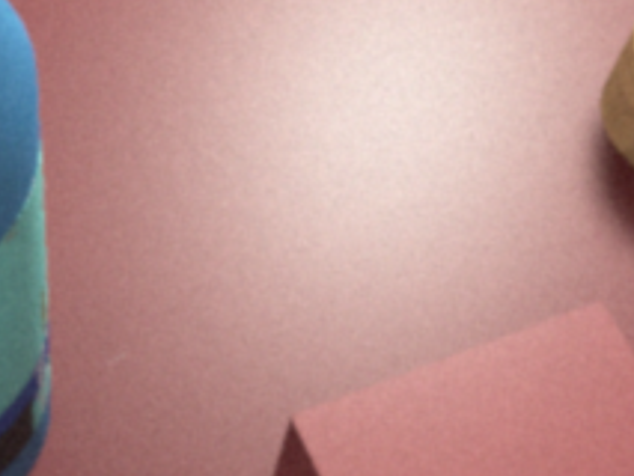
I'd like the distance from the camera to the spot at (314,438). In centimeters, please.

20.9 centimeters.

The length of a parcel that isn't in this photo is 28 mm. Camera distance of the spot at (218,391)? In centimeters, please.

27.7 centimeters.

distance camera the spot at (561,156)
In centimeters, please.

32.5 centimeters.

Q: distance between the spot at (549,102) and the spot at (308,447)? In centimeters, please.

15.5 centimeters.

